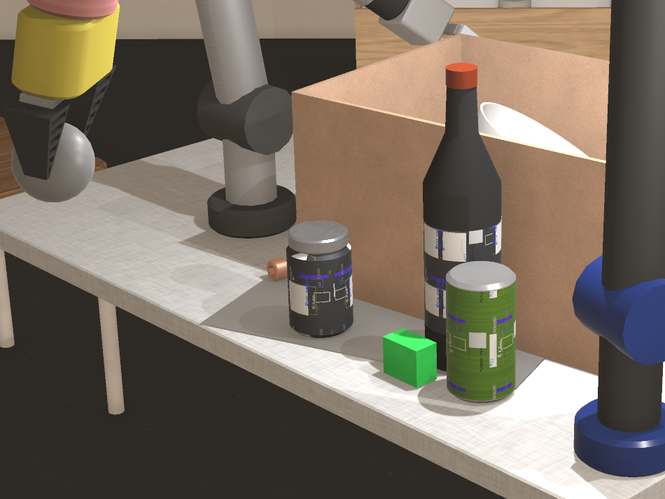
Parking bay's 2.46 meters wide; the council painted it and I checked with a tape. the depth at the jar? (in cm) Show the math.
Actual size ≈ 6.5 cm
Endpoints: (288, 280), (351, 278)
Apparent size = √((351 - 288)² + (280 - 278)²) = 63 px
Focal length ≈ 1660 px
Distance = focal length · actual size / apparent size = 1660 · 6.5 / 63 = 171.3 cm
